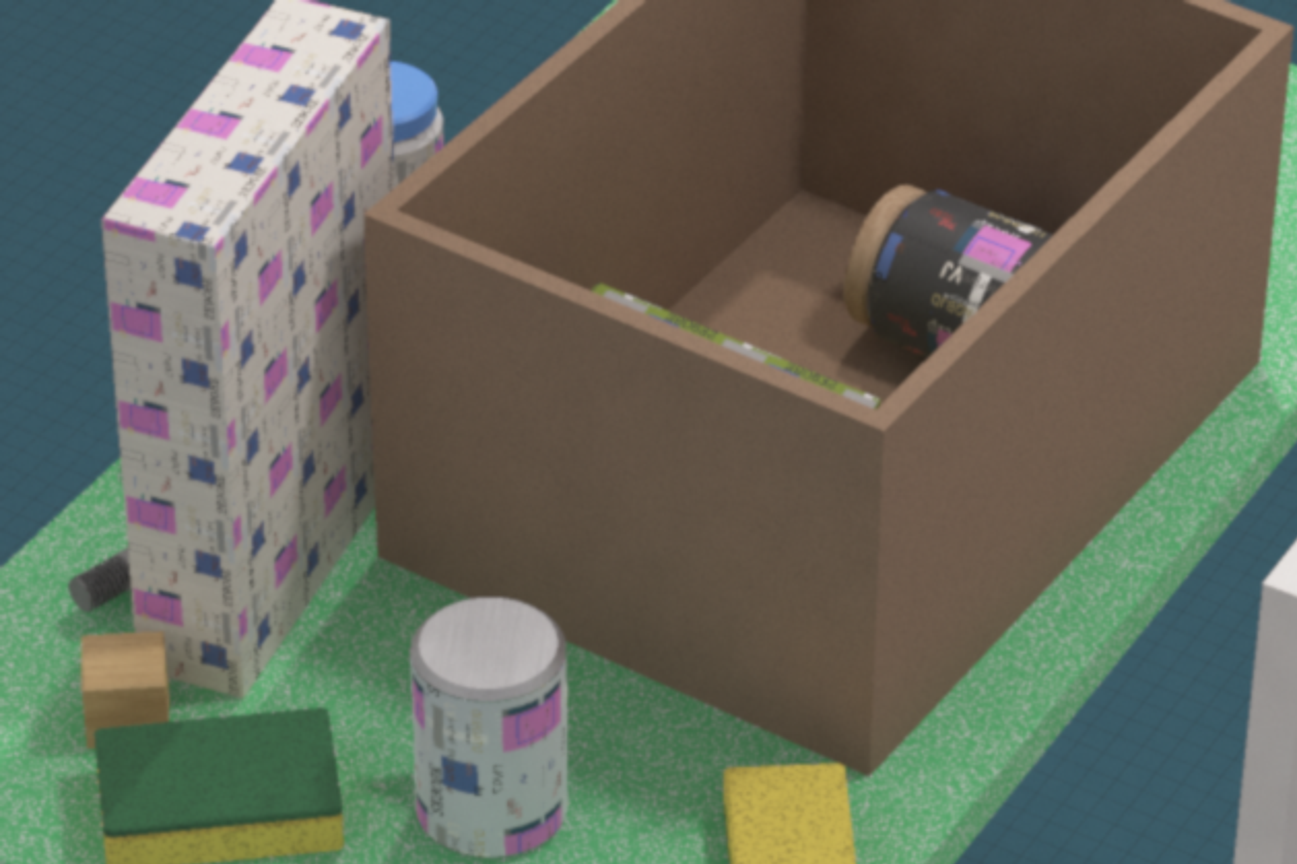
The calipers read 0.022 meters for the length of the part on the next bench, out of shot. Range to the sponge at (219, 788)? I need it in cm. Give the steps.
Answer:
Real size ≈ 11.3 cm
Edges: (102, 800), (336, 778)
Size in pixels = sqrt((336 - 102)^2 + (800 - 778)^2) = 235 px
Focal length ≈ 5300 px
Depth = focal length * real size / size in pixels = 5300 * 11.3 / 235 = 254.9 cm
